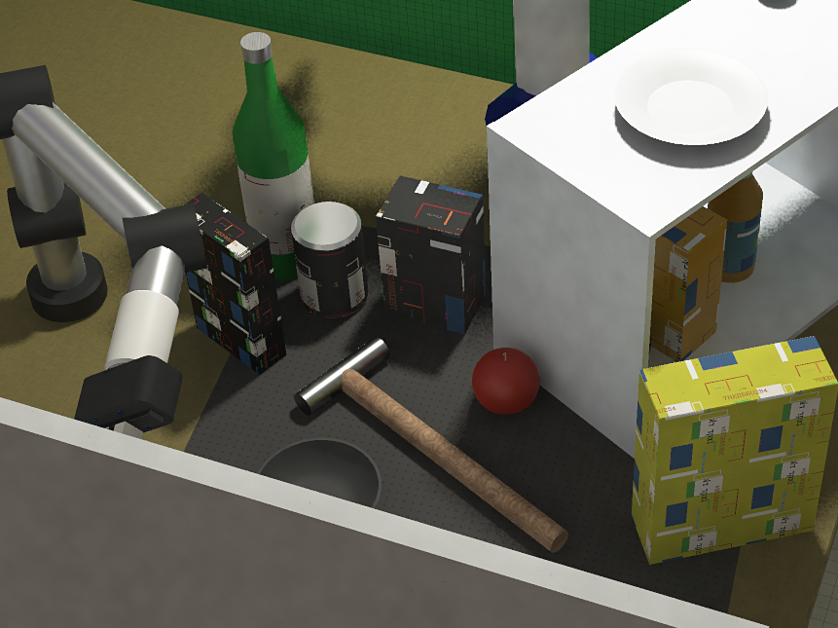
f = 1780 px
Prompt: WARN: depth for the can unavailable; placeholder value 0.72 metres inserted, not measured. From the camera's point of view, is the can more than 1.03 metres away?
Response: yes

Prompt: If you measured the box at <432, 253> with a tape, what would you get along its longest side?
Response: 0.16 metres

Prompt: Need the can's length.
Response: 0.12 metres

